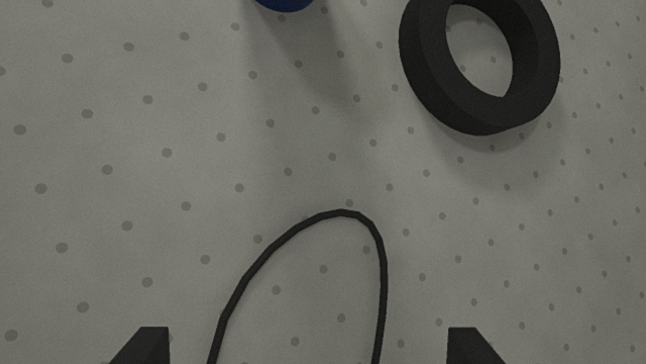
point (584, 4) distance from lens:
36.5 cm
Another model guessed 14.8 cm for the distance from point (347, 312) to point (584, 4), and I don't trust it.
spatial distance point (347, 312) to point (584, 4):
31.8 cm
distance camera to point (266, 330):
23.5 cm
